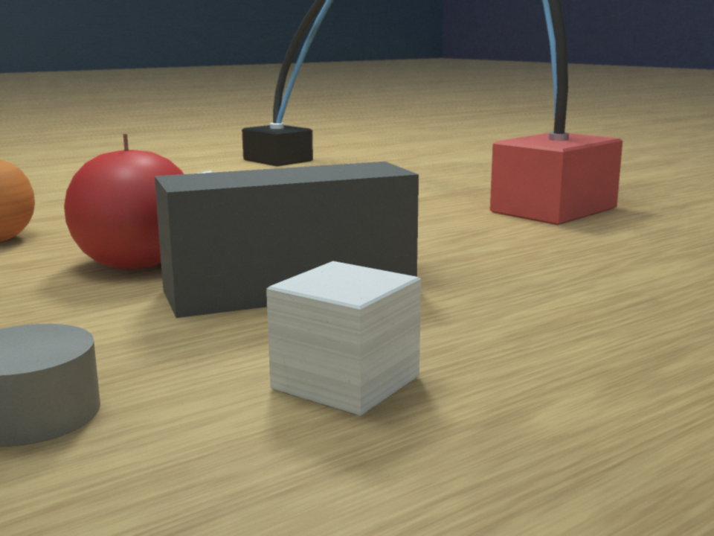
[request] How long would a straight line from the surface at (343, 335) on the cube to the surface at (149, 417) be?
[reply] Around 8.2cm.
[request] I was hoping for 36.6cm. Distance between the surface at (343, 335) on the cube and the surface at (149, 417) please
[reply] Around 8.2cm.
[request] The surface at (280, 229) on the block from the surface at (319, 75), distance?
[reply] Around 211.3cm.
